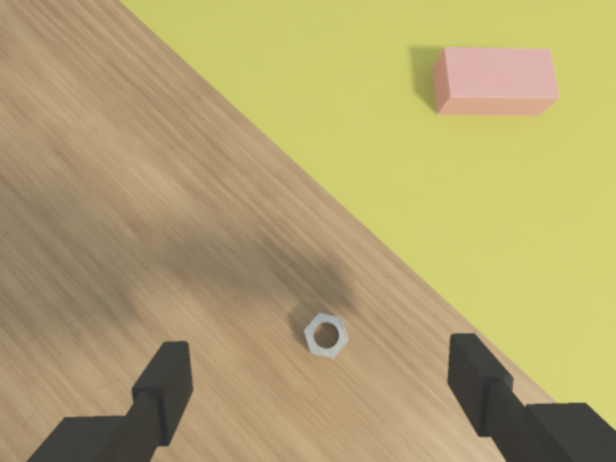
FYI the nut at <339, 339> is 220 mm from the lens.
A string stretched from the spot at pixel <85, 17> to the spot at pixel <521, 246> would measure 336 mm.
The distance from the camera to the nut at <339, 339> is 220 mm.
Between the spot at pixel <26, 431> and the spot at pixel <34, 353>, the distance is 40 mm.
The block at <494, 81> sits 257 mm from the camera.
